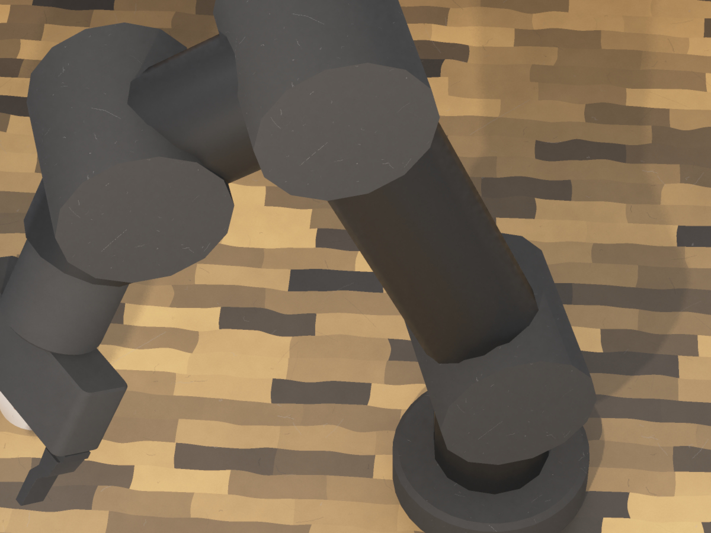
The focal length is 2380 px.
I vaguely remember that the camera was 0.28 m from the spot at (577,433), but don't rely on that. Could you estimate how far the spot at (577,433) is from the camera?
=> 1.66 m
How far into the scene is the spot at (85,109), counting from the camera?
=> 1.37 m
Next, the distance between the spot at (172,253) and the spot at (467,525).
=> 0.34 m
